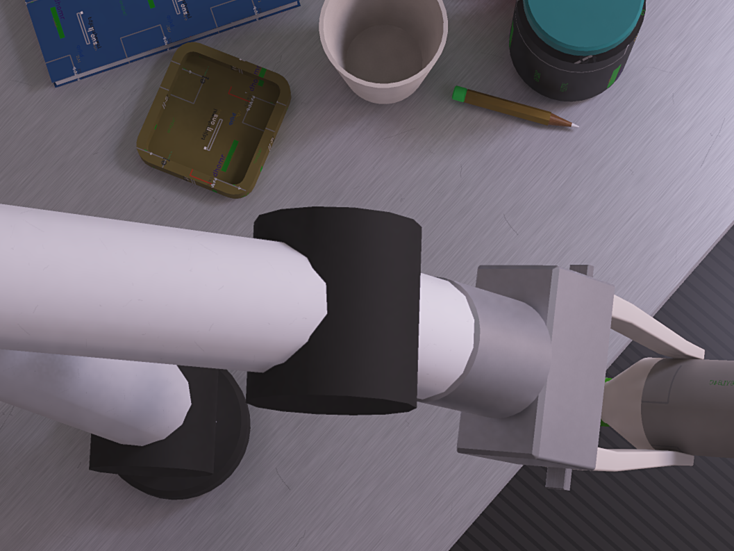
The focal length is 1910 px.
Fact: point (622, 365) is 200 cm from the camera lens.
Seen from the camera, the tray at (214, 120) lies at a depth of 139 cm.
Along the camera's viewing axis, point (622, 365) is 200 cm out.
